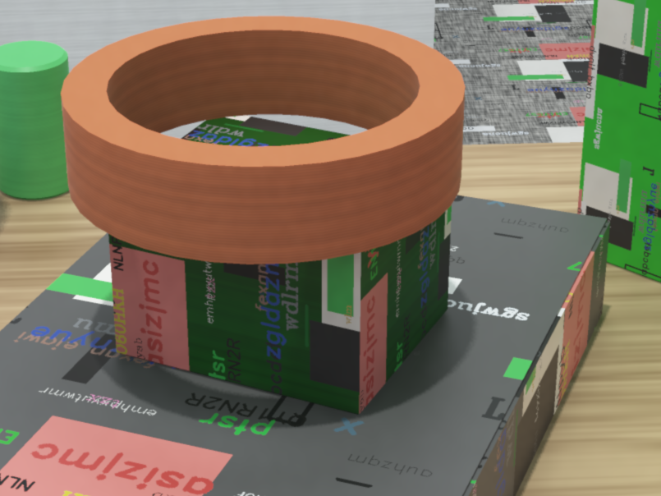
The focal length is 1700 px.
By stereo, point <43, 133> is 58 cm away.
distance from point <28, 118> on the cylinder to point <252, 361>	19 cm
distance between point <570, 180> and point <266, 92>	18 cm
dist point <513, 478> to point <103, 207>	13 cm
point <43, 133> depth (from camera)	58 cm
